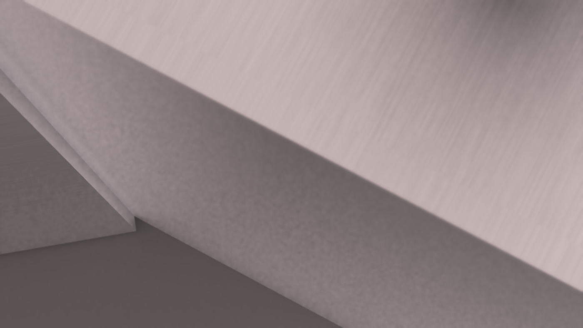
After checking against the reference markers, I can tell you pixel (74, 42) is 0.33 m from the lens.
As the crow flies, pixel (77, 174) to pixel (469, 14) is 0.365 m.
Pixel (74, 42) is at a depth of 0.33 m.
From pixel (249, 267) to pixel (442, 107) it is 0.475 m.
